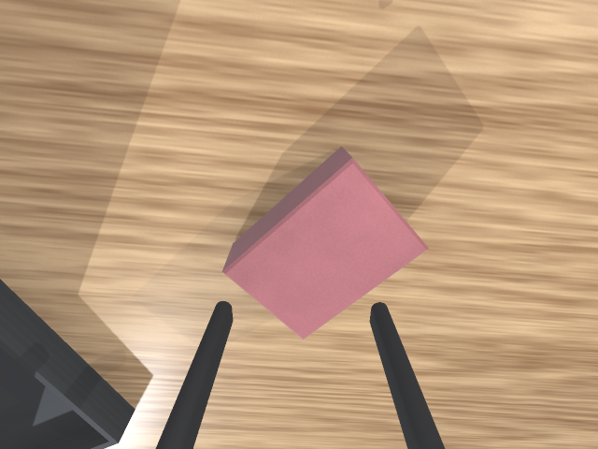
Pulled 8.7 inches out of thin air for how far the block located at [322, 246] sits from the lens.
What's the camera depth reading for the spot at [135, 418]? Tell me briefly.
The distance from the camera to the spot at [135, 418] is 8.5 inches.

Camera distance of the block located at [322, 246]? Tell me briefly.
The z-distance from the camera to the block located at [322, 246] is 5.2 inches.

